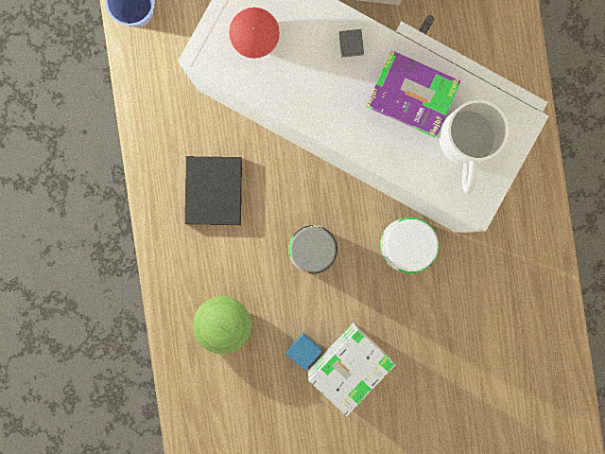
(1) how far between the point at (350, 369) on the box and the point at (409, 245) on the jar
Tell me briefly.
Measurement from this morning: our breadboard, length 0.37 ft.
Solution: About 0.6 ft apart.
